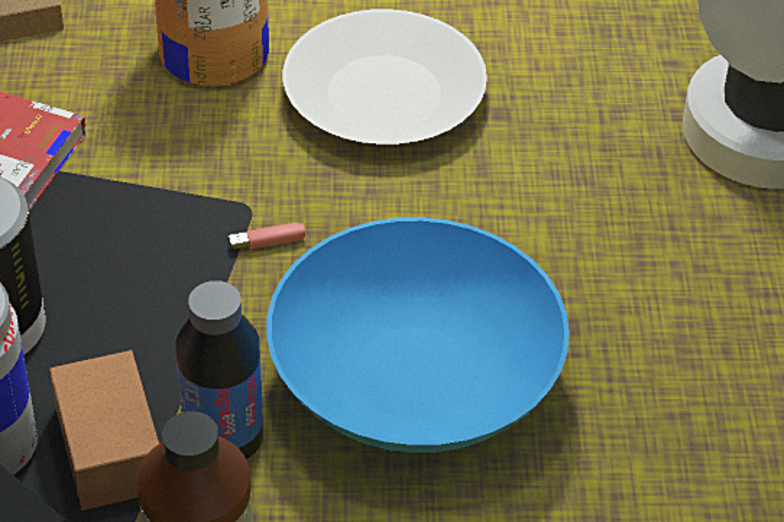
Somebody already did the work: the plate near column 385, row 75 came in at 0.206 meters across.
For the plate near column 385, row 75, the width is 0.206 meters.
